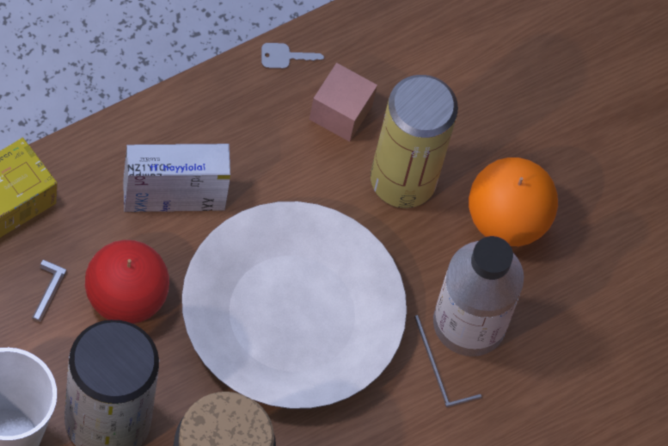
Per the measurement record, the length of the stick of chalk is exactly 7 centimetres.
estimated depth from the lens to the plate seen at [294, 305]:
268 centimetres
